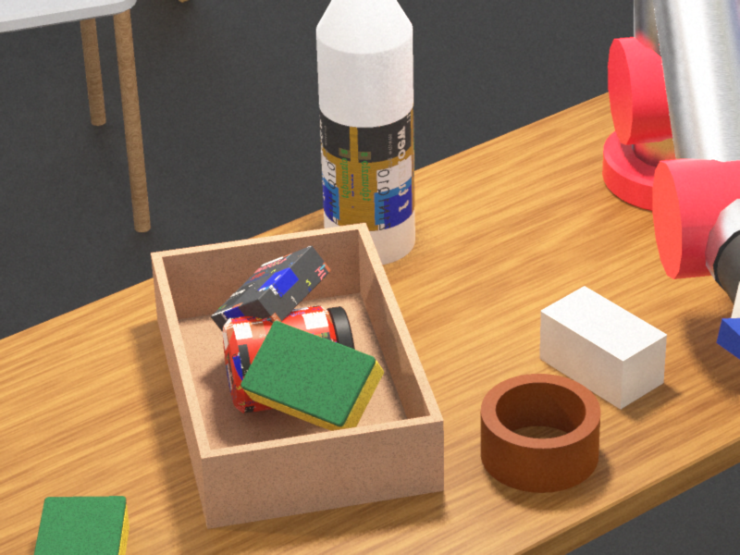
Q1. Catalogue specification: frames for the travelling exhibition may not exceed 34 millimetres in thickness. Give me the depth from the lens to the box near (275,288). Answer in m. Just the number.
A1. 1.91

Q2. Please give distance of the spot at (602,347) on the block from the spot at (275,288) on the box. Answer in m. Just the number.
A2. 0.29

